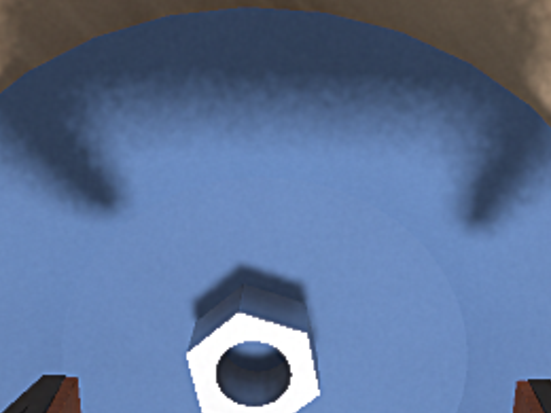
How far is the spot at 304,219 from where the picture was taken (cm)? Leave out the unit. 15.8
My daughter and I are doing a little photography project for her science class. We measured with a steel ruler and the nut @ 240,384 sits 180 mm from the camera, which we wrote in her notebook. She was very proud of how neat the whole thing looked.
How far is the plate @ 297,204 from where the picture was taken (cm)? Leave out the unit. 17
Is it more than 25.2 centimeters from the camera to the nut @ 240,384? No
